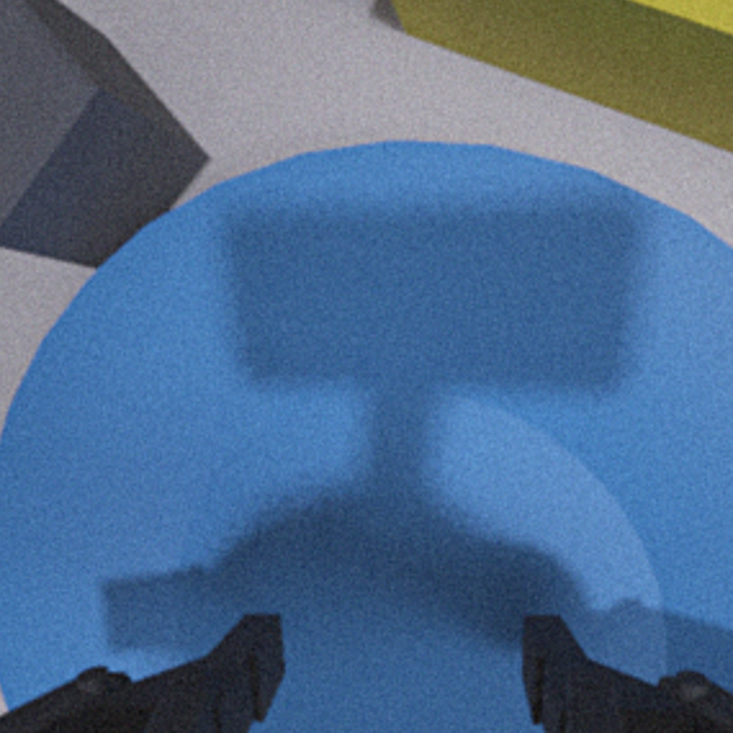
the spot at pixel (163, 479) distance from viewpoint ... 13.2 cm
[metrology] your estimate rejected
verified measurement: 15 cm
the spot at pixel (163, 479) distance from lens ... 15 cm
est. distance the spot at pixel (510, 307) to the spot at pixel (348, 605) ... 8 cm
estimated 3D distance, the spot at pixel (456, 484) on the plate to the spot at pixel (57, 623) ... 11.1 cm
